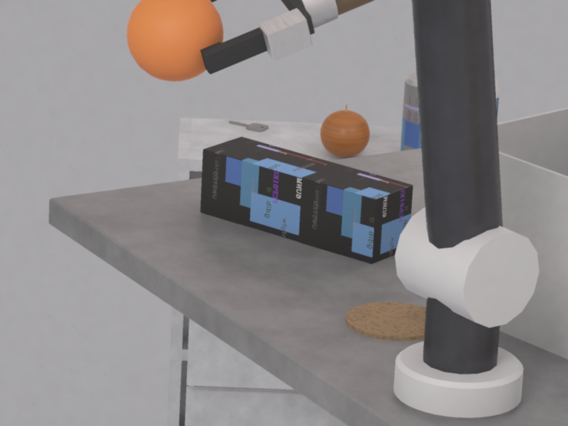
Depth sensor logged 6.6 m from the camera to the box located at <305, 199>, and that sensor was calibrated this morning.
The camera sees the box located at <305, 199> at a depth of 6.6 m.
